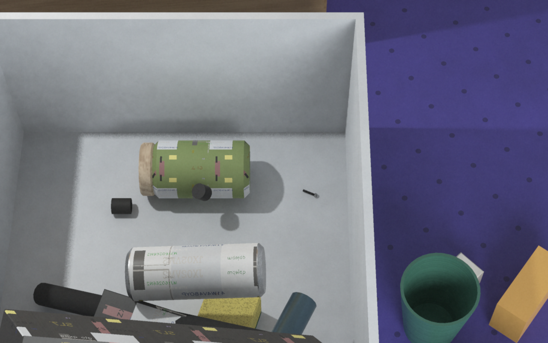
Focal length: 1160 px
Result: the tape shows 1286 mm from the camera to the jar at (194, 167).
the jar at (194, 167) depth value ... 1286 mm
